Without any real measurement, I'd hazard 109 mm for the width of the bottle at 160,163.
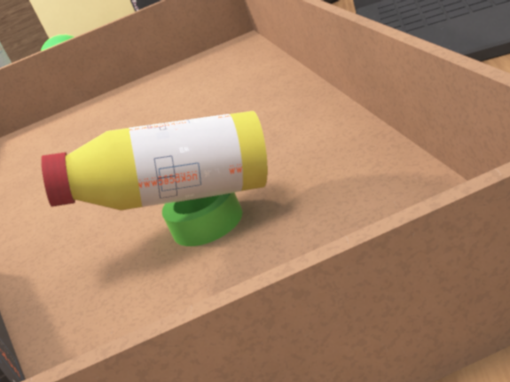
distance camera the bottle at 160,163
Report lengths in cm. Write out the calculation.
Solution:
Physical size ~ 4.6 cm
Edge pixels: (148, 125), (160, 204)
Size in pixels = sqrt((160 - 148)**2 + (204 - 125)**2) = 80 px
Focal length ~ 610 px
Distance from the camera = focal length * physical size / size in pixels = 610 * 4.6 / 80 = 35.1 cm
